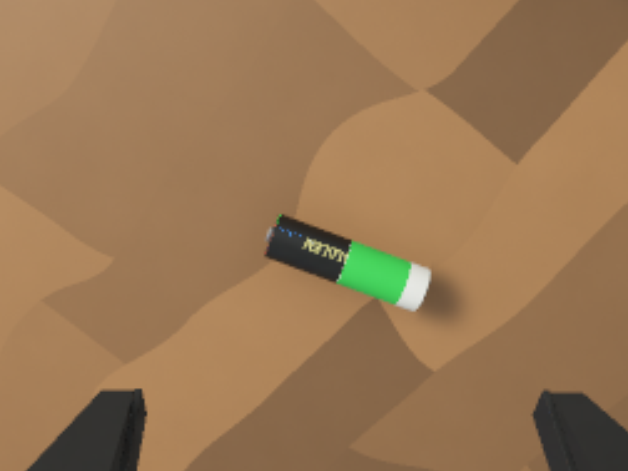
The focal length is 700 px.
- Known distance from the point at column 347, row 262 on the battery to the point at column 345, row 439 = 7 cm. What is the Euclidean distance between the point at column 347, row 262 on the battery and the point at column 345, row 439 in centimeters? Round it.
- Going straight from the point at column 347, row 262 on the battery to the point at column 345, row 439 covers 7 cm.
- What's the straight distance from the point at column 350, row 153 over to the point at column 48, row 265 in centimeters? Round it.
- A straight line from the point at column 350, row 153 to the point at column 48, row 265 would be 10 cm long.
